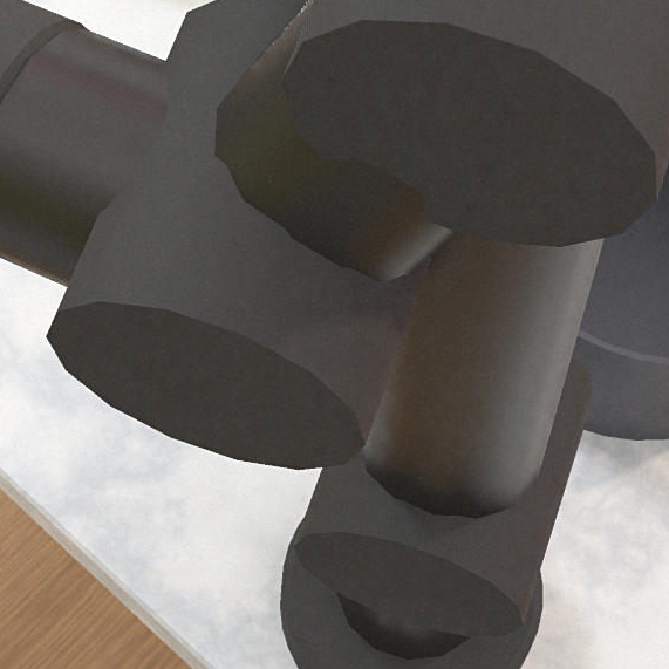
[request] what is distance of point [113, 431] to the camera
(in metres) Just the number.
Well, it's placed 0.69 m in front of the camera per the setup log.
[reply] 0.69
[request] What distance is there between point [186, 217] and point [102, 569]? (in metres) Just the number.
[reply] 0.33
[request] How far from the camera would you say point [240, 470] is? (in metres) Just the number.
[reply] 0.69
